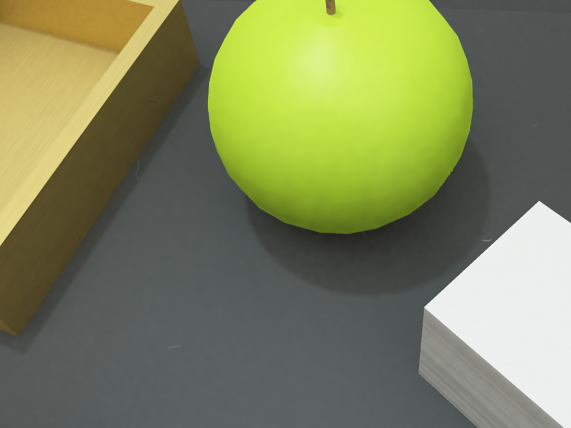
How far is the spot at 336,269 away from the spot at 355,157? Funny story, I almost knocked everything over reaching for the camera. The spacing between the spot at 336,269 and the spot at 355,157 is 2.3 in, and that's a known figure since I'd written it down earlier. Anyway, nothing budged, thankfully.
2.3 in.
